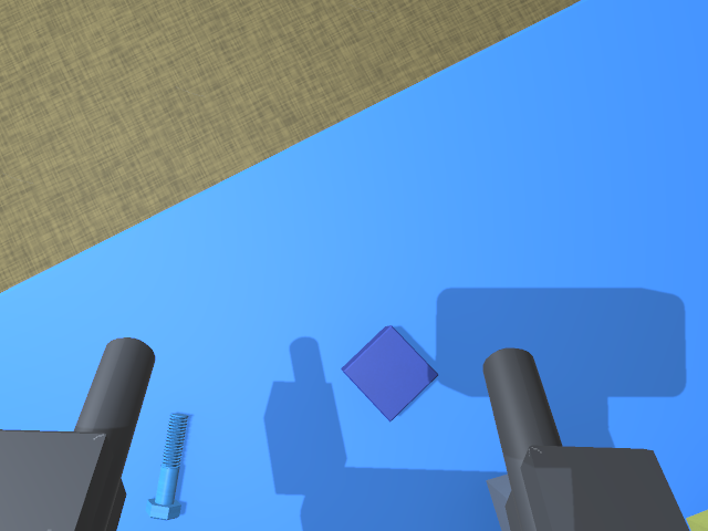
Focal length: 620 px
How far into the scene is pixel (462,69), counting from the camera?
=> Approximately 28.8cm
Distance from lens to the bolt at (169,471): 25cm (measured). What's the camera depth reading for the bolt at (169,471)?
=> 25cm
